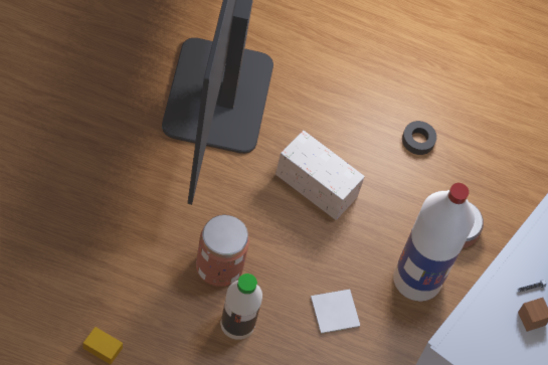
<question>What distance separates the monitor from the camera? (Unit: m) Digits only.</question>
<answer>2.43</answer>
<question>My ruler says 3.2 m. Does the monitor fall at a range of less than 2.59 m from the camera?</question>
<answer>No</answer>
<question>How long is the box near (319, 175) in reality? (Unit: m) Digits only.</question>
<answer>0.19</answer>
